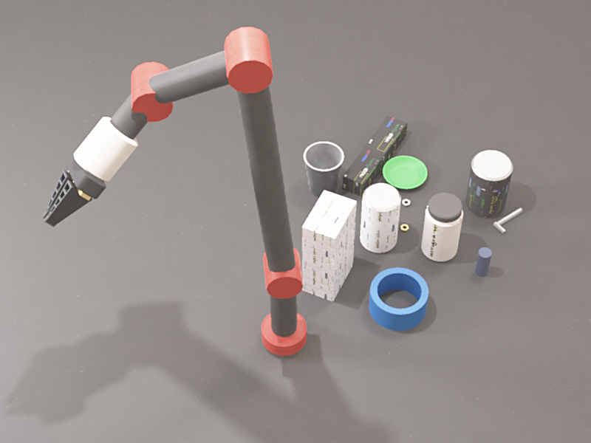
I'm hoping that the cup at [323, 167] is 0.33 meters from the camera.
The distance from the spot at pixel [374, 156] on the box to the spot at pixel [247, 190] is 0.25 meters.
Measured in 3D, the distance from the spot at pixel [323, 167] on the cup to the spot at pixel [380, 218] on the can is 0.22 meters.
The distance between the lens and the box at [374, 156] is 2.21 meters.
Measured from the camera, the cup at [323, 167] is 2.21 meters away.
